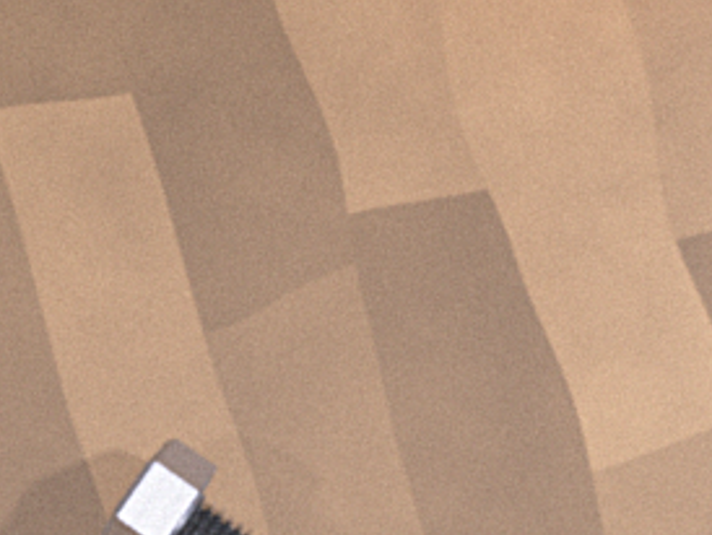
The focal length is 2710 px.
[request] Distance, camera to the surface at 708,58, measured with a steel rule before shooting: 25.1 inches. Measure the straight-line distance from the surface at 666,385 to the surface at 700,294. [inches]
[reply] 0.9 inches
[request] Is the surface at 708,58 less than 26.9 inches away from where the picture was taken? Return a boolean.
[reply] True
